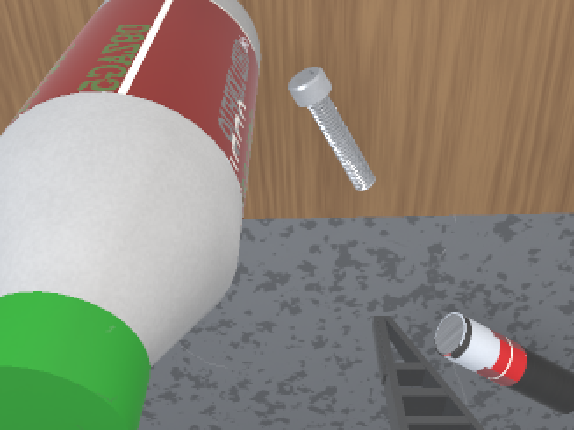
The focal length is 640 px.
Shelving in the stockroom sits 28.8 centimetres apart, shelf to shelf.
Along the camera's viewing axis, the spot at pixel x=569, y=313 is 27 centimetres out.
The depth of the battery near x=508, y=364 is 26.4 centimetres.
